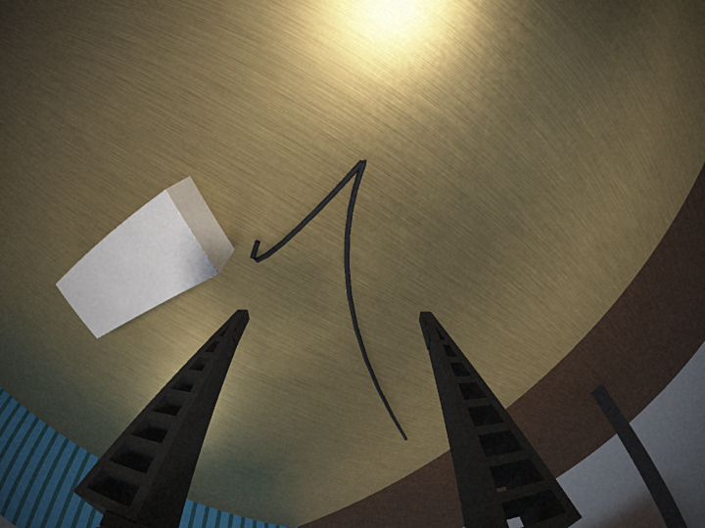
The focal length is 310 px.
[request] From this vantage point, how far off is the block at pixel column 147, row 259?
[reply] around 16.3 centimetres
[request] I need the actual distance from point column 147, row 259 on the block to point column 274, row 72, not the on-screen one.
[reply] around 13.3 centimetres
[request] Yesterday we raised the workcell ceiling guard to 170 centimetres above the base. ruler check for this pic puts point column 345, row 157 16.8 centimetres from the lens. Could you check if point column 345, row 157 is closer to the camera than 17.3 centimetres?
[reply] yes
